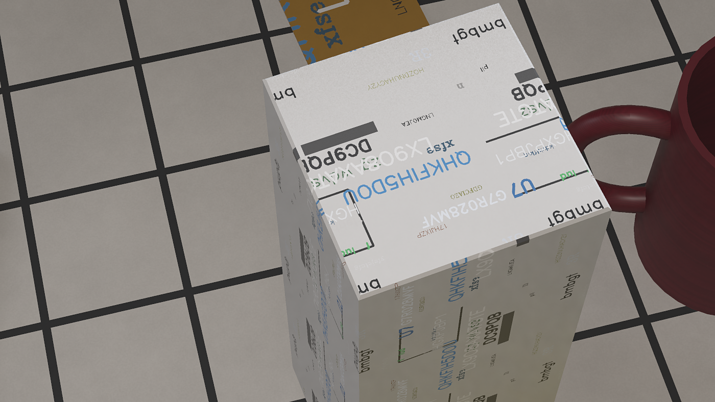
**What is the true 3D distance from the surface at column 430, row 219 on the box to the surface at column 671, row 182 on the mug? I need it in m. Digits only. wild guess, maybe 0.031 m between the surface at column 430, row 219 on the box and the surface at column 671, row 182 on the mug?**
0.178

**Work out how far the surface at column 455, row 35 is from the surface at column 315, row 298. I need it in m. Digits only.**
0.087

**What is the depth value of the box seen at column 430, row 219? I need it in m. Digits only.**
0.362

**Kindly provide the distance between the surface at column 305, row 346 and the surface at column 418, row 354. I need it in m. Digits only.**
0.098

